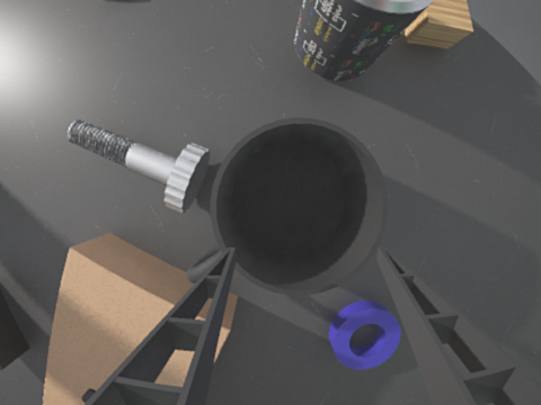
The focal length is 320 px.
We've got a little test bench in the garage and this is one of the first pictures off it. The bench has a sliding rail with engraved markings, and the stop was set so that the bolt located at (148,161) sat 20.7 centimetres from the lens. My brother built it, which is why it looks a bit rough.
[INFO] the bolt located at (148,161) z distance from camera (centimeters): 20.7
